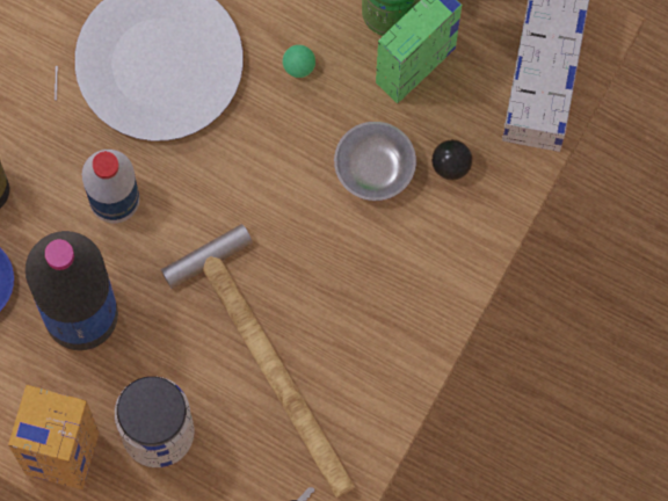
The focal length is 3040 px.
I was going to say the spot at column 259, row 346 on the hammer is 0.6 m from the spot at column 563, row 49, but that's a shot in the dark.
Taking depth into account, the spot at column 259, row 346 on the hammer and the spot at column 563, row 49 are 0.5 m apart.
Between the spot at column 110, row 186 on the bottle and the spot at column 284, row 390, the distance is 0.31 m.
